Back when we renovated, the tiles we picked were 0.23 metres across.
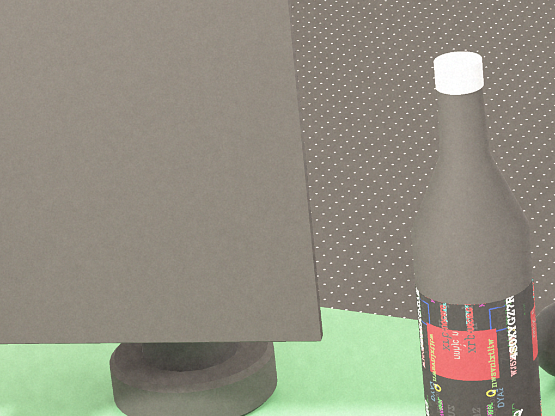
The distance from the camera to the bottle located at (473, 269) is 1.76 metres.
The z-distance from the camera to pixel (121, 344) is 2.03 metres.
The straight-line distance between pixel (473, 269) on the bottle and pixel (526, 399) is 0.11 metres.
